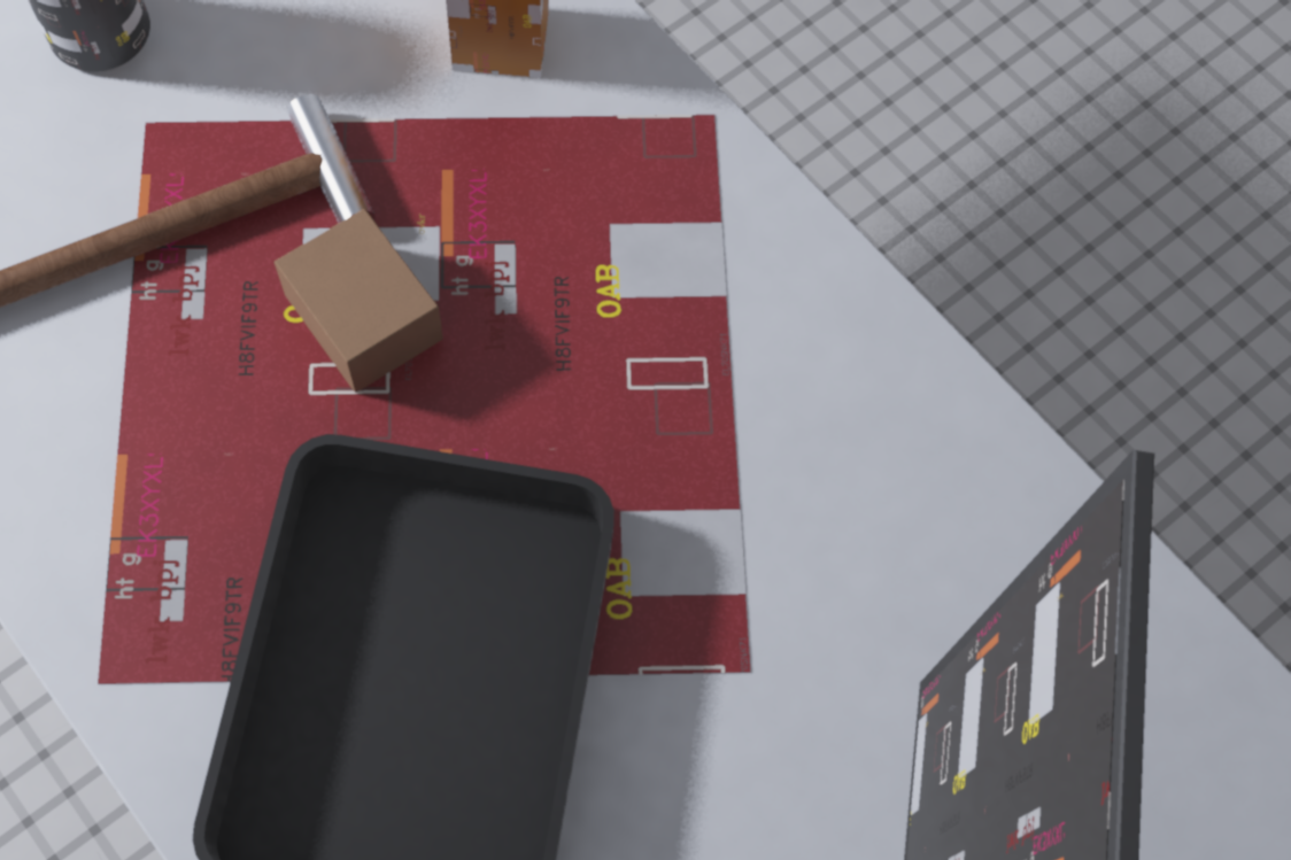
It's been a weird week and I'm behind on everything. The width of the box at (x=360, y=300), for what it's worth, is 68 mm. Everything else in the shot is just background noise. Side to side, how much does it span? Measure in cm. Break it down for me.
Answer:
True span = 6.8 cm (your figure)
There's nothing to calculate: the width is 6.8 cm.
